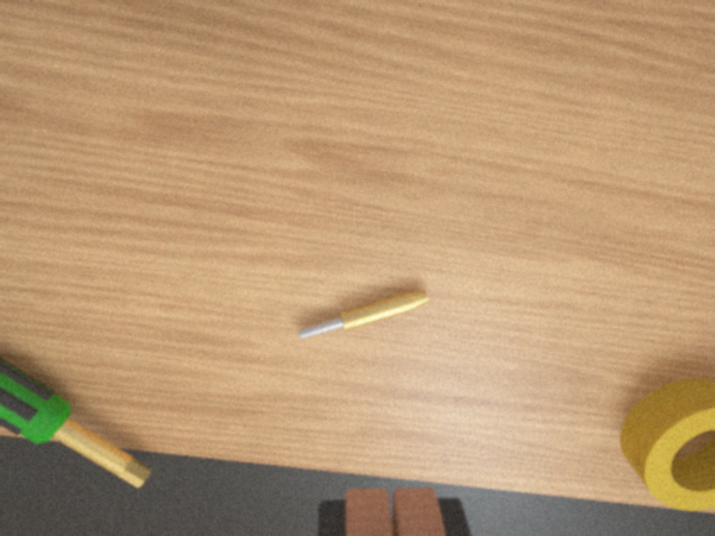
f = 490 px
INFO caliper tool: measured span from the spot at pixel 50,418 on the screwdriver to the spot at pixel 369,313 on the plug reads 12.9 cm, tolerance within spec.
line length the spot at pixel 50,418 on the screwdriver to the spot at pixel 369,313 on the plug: 12.9 cm
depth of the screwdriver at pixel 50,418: 18.8 cm
